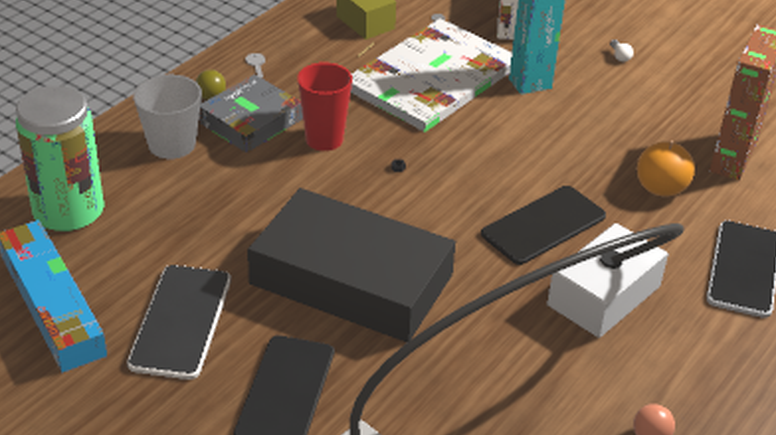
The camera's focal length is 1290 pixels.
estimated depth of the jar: 4.6 feet
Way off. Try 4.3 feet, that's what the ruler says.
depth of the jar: 4.3 feet
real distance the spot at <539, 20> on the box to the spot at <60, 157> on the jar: 1.9 feet
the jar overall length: 0.5 feet
